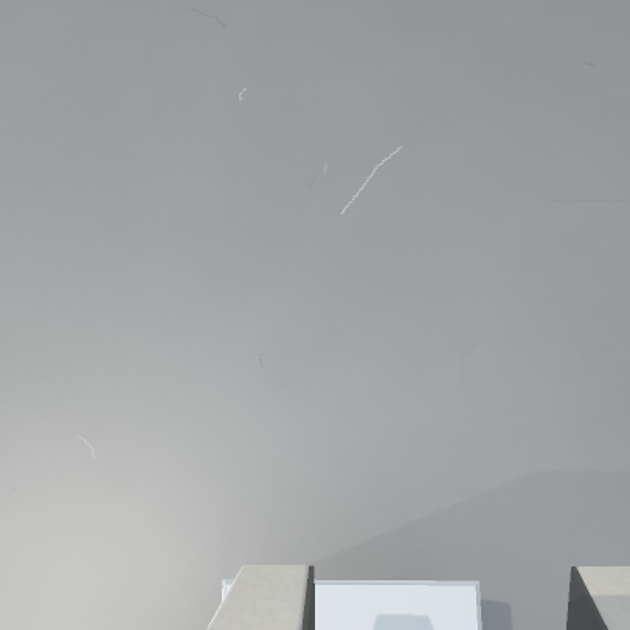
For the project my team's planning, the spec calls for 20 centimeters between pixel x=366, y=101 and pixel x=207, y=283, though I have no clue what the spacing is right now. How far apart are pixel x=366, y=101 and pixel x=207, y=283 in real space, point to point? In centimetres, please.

7.5

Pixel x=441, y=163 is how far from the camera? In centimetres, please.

22.9

